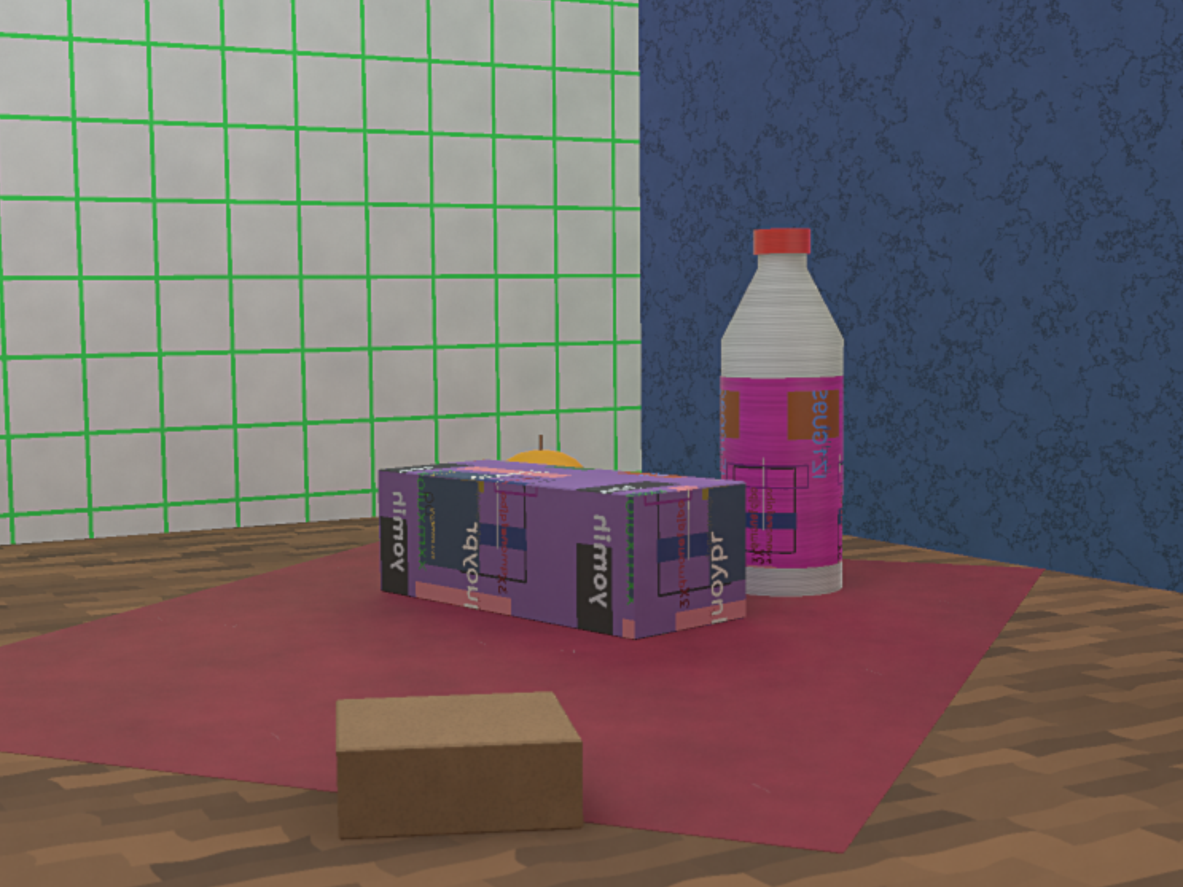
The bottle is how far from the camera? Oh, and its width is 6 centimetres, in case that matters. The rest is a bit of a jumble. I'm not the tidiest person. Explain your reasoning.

Actual size = 6.0 cm (given)
Endpoints: (722, 412), (843, 412)
Size in the image = 843 - 722 = 121 px
Focal length ≈ 1630 px
Depth = focal length * actual size / size in the image = 1630 * 6.0 / 121 = 80.8 cm
